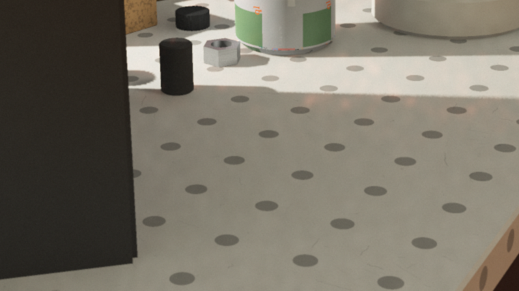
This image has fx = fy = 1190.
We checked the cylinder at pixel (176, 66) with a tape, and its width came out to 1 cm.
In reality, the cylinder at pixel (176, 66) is 1 cm wide.
